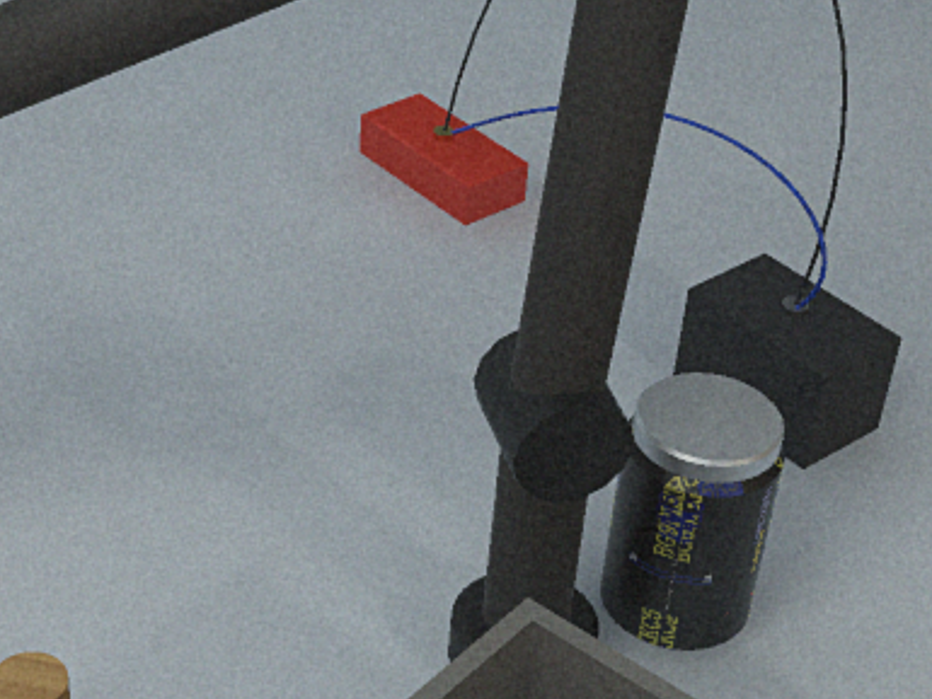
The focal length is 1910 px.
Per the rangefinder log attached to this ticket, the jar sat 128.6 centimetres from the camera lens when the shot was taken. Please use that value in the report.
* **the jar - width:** 10.4 centimetres.
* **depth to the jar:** 128.6 centimetres.
